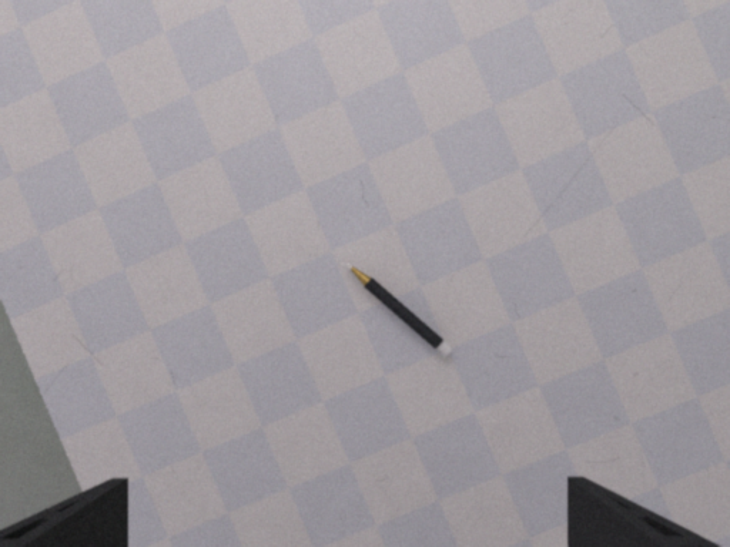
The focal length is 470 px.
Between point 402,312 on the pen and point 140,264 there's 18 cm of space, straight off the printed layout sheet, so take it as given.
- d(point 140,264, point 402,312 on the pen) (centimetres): 18
